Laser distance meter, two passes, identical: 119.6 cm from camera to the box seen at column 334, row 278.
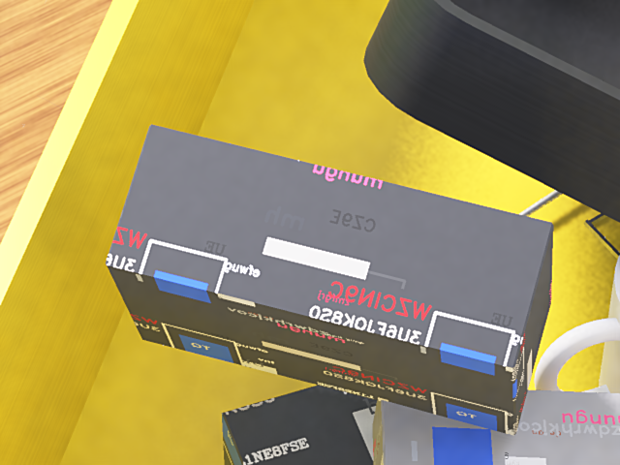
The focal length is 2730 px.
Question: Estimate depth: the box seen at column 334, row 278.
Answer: 119.6 cm

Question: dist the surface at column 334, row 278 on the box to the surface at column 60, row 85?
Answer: 40.7 cm

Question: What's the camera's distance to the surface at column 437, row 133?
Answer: 153.2 cm

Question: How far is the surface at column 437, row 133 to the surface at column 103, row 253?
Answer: 23.8 cm

